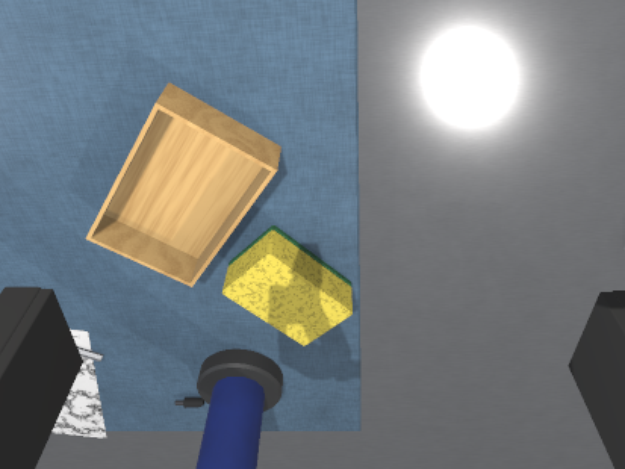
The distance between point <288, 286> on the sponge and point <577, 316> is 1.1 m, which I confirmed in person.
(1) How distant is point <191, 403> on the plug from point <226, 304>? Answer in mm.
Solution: approx. 125 mm
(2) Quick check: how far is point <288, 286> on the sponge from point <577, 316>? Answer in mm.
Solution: 1100 mm
